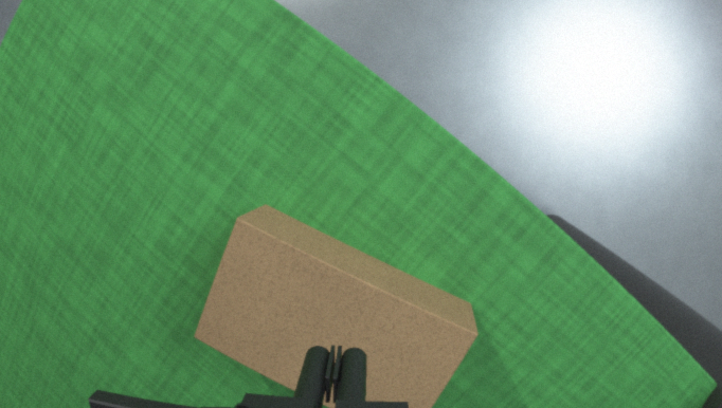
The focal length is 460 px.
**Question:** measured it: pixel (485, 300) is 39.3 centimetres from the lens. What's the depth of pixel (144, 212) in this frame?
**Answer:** 42.6 centimetres.

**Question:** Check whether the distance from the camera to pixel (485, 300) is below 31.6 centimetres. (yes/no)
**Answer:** No.

